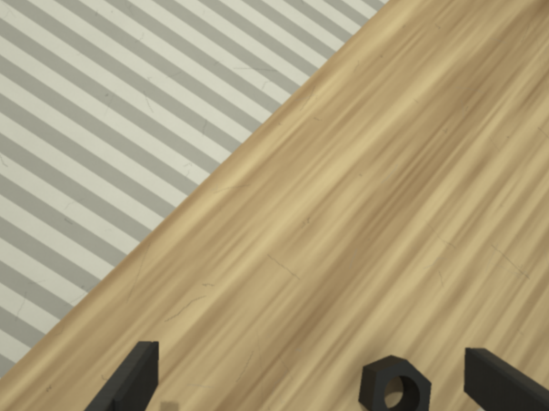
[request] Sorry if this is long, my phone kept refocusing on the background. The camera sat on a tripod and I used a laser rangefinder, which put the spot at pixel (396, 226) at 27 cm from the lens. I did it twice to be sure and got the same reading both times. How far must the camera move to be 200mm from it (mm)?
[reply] 70mm
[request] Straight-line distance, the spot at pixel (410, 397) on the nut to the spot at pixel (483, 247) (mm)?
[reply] 108mm
